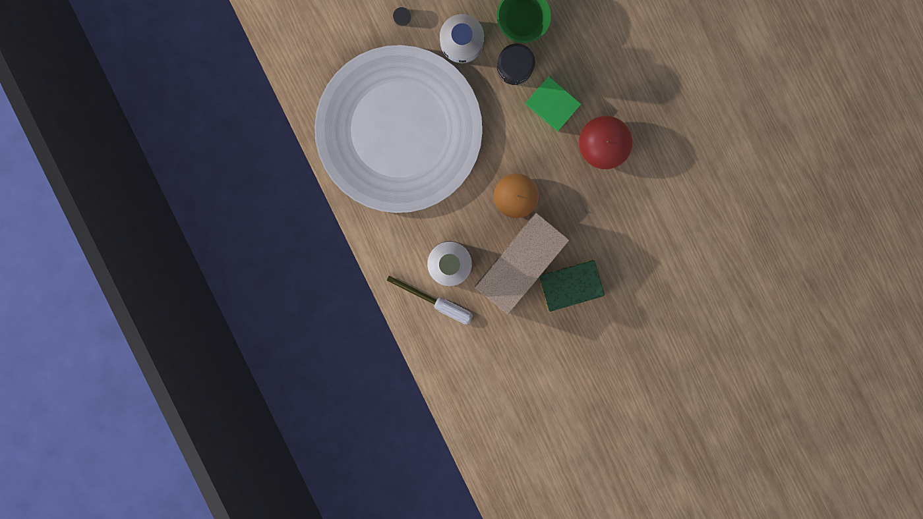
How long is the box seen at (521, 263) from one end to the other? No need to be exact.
14 centimetres
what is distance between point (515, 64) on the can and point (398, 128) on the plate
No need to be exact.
23 centimetres
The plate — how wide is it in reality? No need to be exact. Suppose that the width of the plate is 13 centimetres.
13 centimetres
